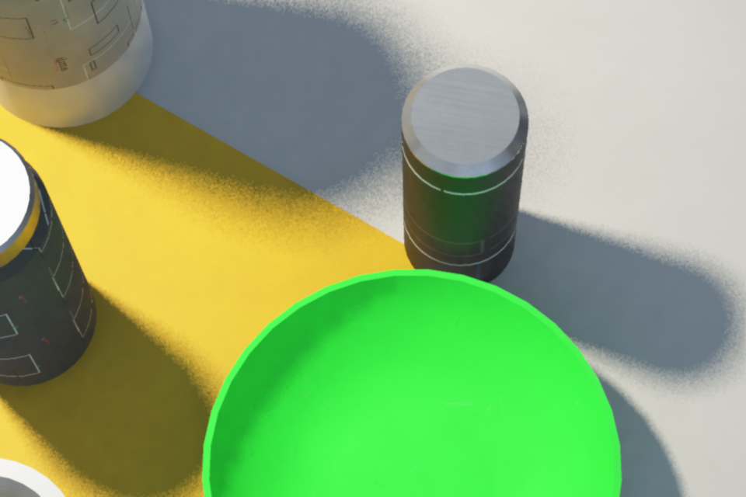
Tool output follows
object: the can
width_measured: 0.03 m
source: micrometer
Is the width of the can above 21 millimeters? Yes
